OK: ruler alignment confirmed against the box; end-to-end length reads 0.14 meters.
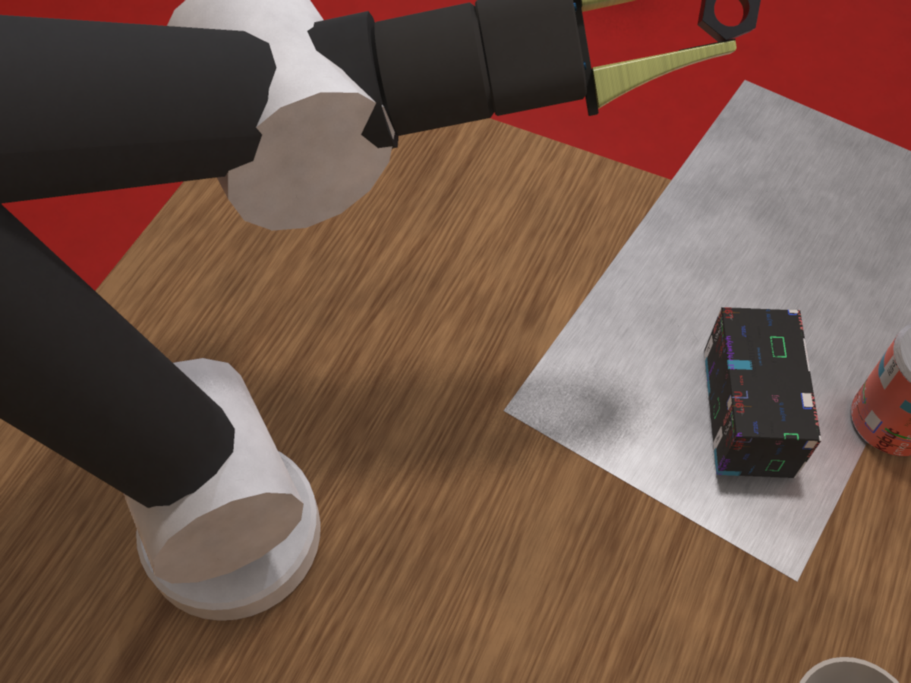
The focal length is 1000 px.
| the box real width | 0.09 meters |
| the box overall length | 0.14 meters |
